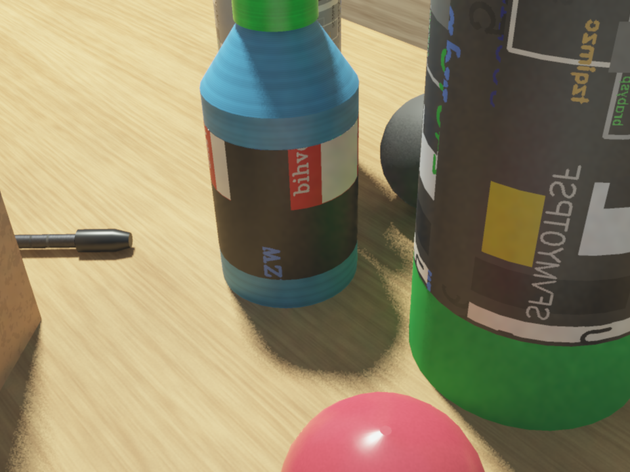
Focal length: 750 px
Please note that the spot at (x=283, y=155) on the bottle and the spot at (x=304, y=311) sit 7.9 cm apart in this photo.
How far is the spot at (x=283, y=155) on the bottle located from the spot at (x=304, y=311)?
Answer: 7.9 cm
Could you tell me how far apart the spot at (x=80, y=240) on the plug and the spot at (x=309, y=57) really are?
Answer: Roughly 15.6 cm
